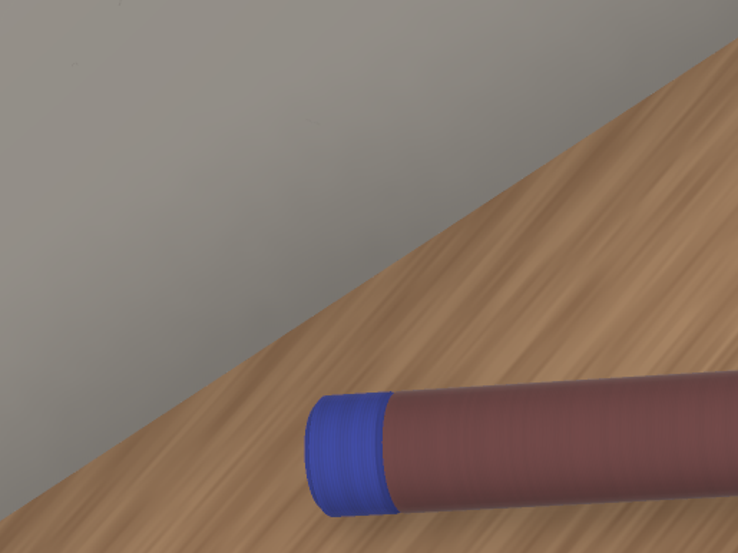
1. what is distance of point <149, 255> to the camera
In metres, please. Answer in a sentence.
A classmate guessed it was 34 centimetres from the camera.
That's 0.499 m.
